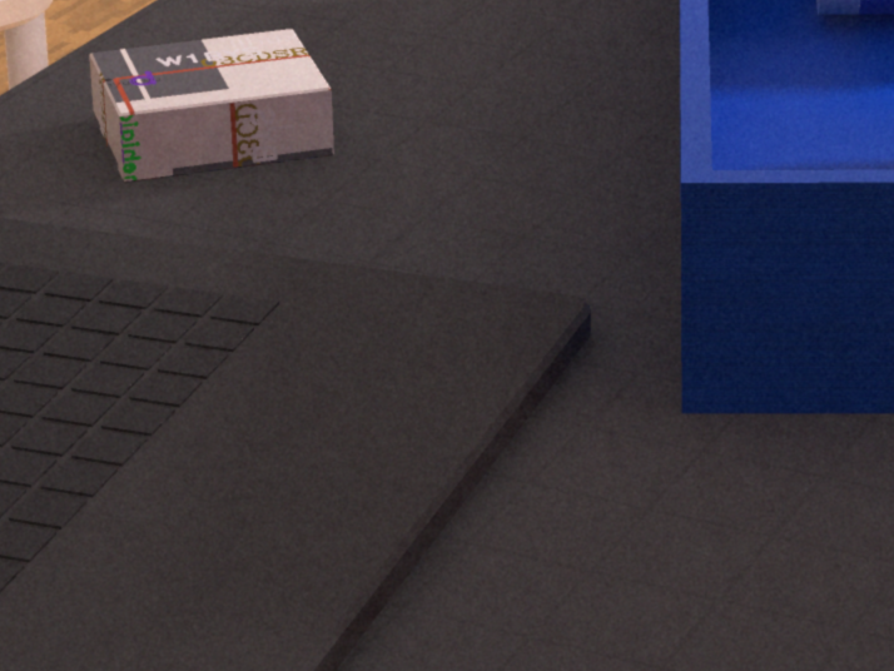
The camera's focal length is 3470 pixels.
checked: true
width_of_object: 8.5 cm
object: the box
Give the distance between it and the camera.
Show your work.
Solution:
True size ≈ 8.5 cm (from the question)
Endpoints: (95, 119), (329, 90)
Apparent size = √((329 - 95)² + (119 - 90)²) = 236 px
Depth = focal length × true size / apparent size = 3470 × 8.5 / 236 = 125.0 cm
